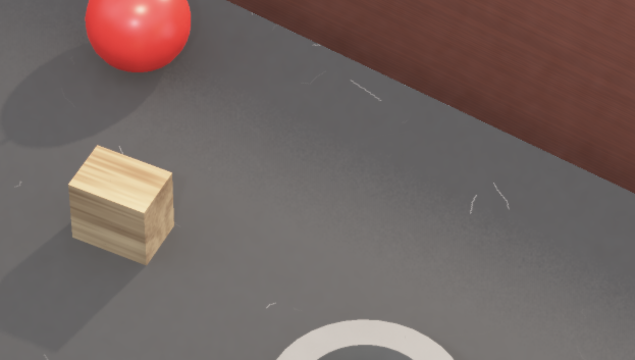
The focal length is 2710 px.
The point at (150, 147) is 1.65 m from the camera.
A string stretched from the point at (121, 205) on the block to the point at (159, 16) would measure 0.15 m.
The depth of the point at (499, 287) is 1.58 m.
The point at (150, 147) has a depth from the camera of 1.65 m.
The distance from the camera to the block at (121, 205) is 1.56 m.
